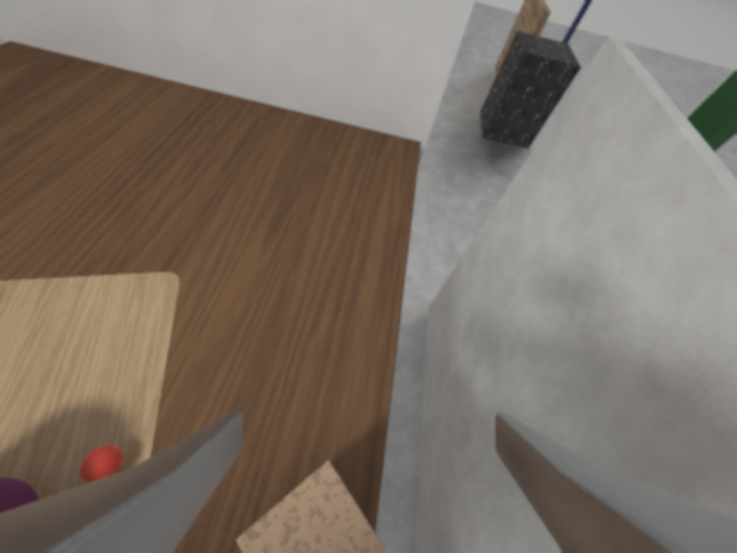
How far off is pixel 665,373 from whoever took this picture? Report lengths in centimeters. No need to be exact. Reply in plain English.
Looks like 26 cm.

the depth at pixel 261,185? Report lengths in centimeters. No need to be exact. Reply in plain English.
46 cm.

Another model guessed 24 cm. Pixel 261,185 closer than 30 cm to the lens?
no

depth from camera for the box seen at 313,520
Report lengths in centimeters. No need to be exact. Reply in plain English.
I'd estimate 18 cm.

